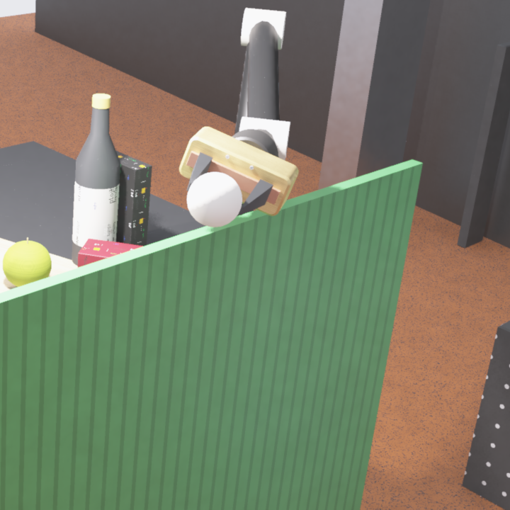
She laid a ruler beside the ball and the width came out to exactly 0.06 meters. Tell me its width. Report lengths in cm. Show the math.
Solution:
Physical span ≈ 6.0 cm, as given
So the width is 6.0 cm.
